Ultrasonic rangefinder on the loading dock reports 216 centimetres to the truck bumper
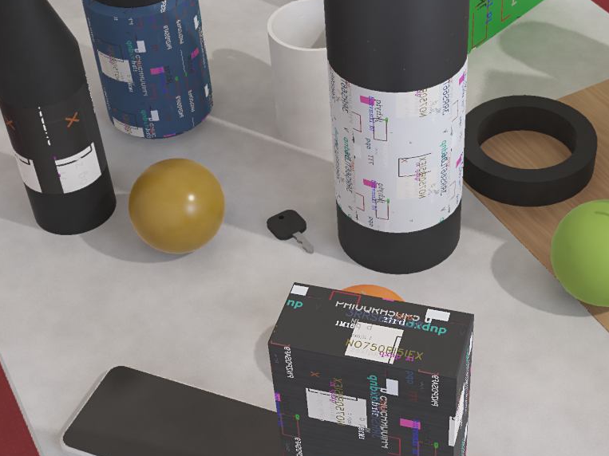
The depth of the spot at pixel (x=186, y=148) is 88 centimetres.
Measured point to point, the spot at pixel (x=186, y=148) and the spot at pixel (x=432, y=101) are 27 centimetres apart.
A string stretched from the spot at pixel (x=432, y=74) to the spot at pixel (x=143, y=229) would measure 23 centimetres.
